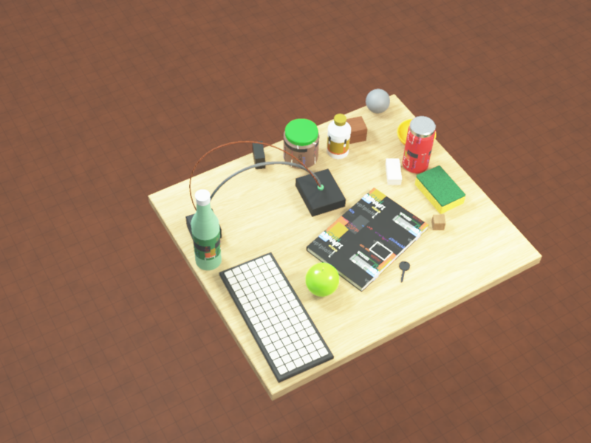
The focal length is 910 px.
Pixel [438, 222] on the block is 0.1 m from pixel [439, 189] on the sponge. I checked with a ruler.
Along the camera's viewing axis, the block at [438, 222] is 2.19 m out.
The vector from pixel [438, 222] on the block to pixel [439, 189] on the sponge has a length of 0.1 m.
